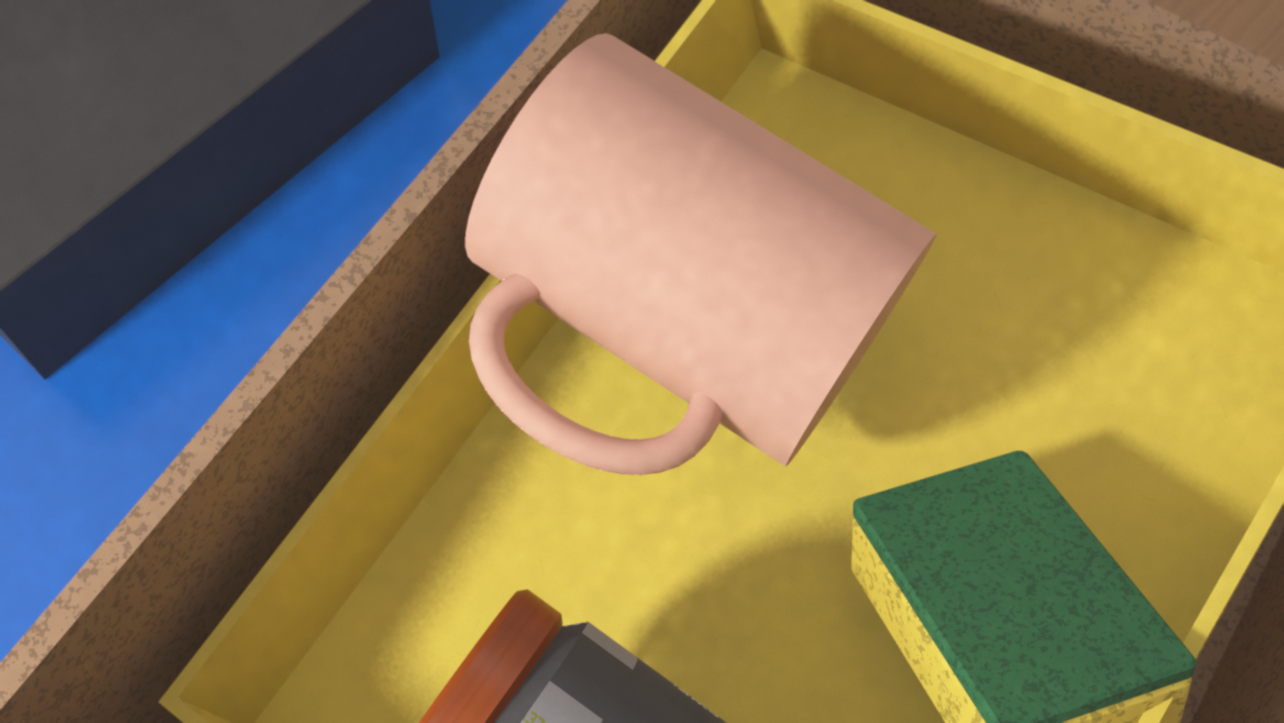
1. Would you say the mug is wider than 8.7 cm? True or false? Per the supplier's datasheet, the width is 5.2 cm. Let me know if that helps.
False.
